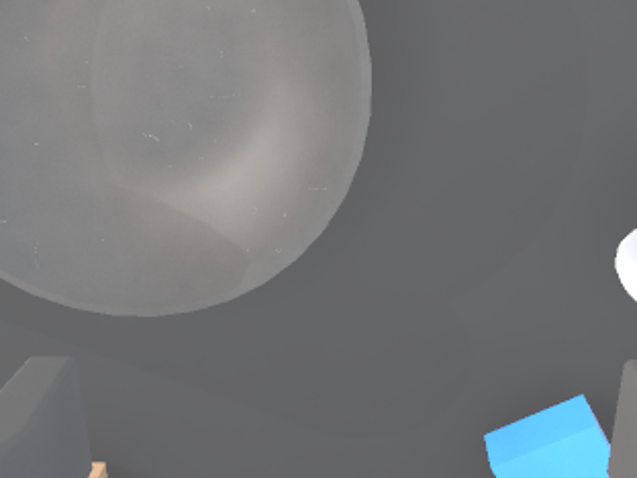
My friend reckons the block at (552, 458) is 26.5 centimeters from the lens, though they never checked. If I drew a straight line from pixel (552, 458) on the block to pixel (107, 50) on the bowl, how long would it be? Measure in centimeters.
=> 21.8 centimeters
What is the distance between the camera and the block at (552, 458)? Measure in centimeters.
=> 28.5 centimeters
